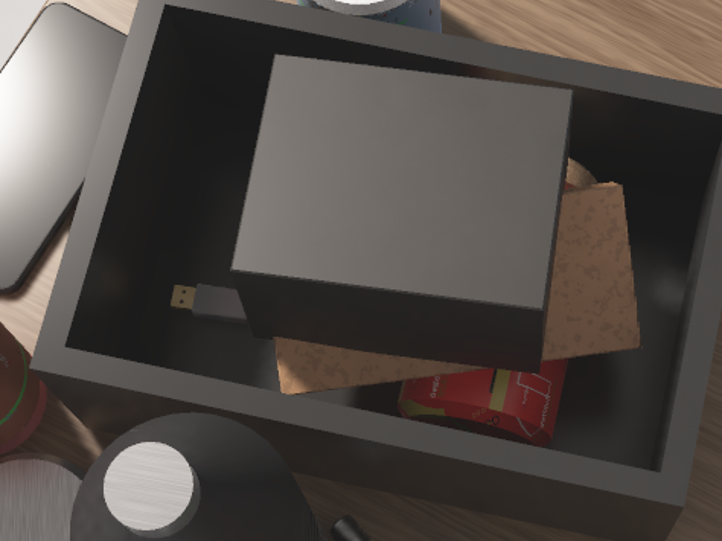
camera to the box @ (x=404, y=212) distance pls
78.2 centimetres
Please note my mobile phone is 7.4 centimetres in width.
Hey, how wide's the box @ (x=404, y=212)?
13.6 centimetres
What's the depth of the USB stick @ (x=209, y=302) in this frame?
93.3 centimetres
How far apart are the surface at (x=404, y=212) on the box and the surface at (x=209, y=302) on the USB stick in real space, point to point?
18.9 centimetres
